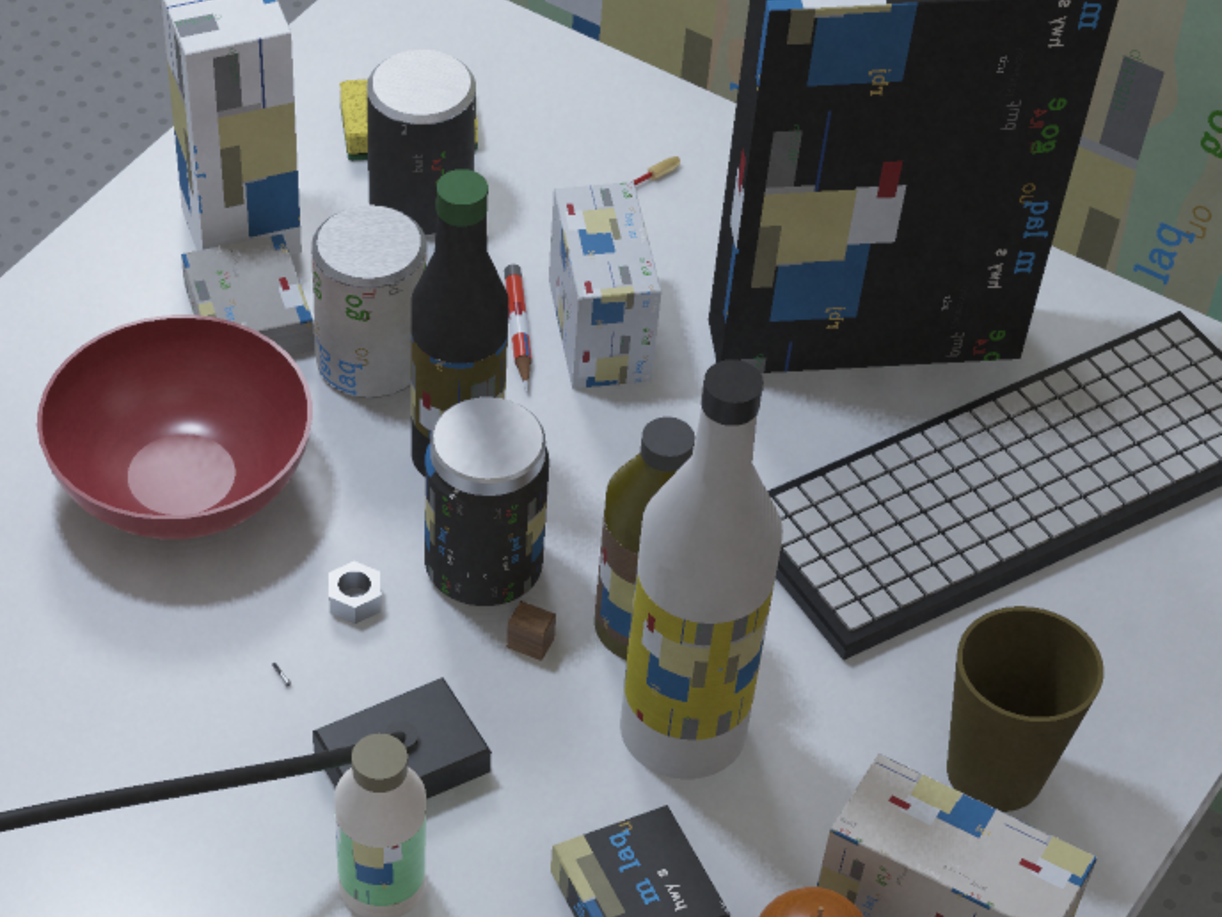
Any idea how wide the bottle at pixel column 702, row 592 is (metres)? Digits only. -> 0.07
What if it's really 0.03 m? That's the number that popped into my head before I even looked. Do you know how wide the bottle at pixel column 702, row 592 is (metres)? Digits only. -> 0.07
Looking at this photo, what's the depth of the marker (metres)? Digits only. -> 1.73
